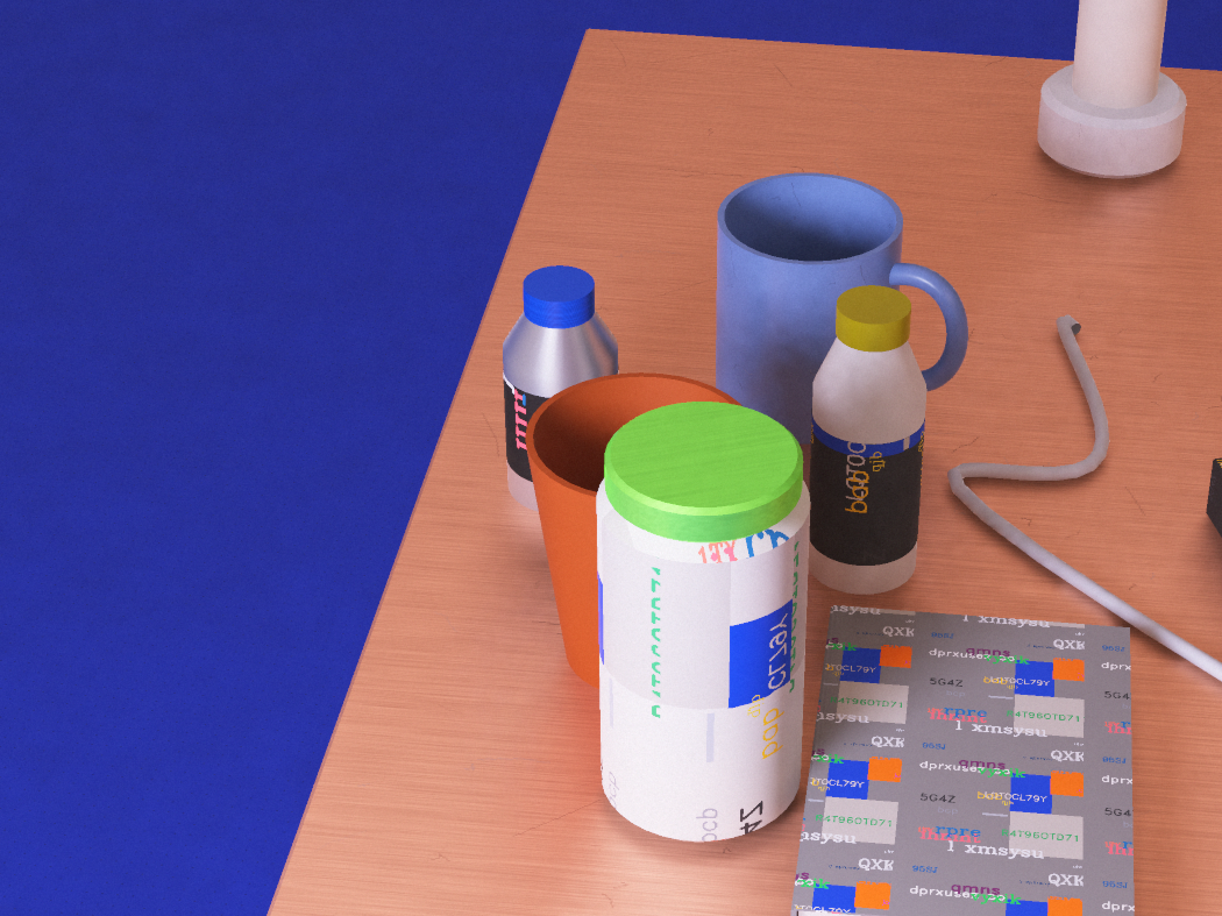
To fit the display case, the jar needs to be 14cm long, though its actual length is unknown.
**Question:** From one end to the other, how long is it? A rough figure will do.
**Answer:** roughly 16cm

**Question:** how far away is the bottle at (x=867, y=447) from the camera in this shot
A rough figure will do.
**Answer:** roughly 112cm

